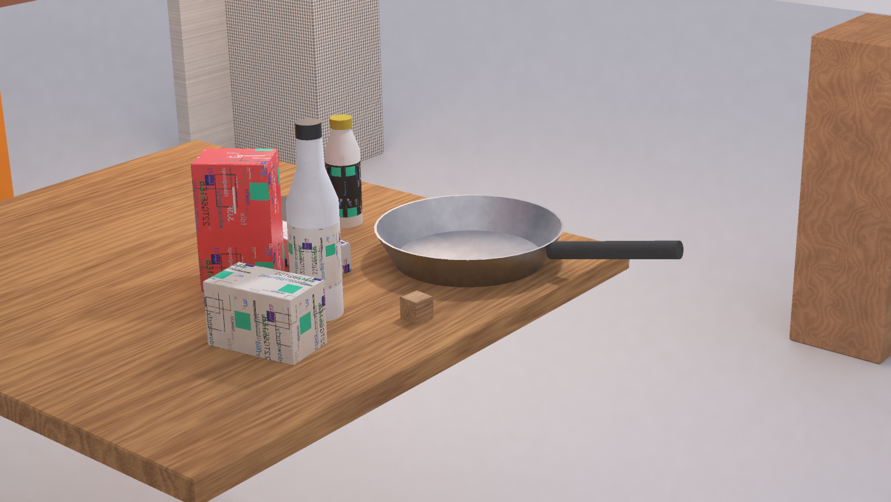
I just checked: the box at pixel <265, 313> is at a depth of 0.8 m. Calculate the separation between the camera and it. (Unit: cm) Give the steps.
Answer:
Distance: about 80.0 cm (as stated)
There's nothing to calculate: the depth is 80.0 cm.
